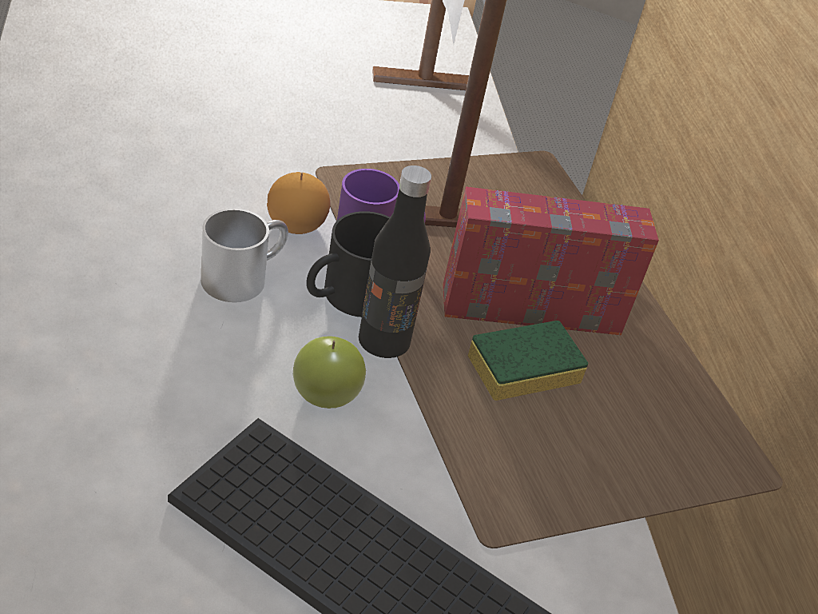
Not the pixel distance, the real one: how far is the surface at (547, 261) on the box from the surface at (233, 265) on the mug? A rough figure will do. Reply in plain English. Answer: As the crow flies, the surface at (547, 261) on the box to the surface at (233, 265) on the mug is 14 inches.
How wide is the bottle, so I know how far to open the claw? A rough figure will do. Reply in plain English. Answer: Measured across, the bottle comes to 2 inches.
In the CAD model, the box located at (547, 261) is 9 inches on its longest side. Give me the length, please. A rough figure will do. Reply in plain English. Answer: The span of the box located at (547, 261) along its longest direction is 9 inches.
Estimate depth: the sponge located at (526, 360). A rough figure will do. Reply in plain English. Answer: The camera sees the sponge located at (526, 360) at a depth of 48 inches.
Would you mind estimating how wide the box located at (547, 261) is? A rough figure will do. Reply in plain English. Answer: Measured across, the box located at (547, 261) comes to 6 inches.
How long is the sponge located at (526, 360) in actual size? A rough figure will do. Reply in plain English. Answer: Along its longest axis, the sponge located at (526, 360) measures 5 inches.
